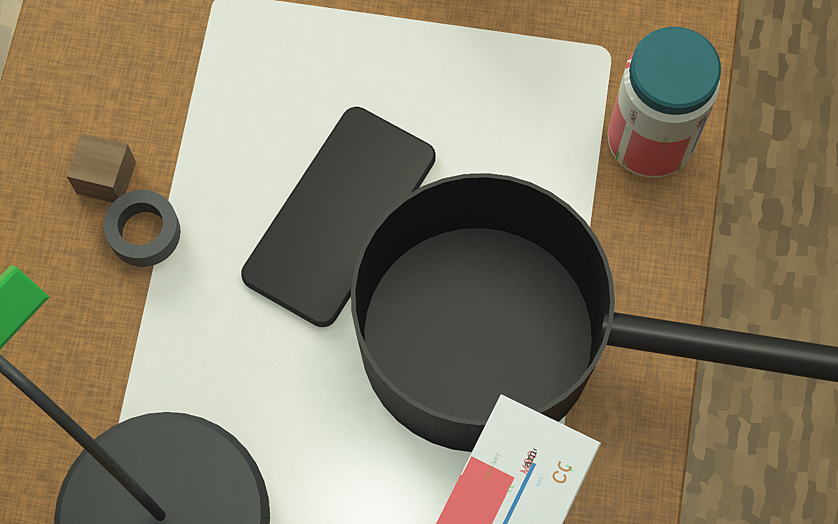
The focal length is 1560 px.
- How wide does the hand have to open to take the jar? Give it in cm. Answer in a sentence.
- It's about 6.2 centimeters across.
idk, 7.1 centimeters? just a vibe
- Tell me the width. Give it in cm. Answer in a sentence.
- I'd say 6.2 centimeters.
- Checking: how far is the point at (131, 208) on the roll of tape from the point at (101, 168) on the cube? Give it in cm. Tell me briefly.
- 3.6 centimeters or so.
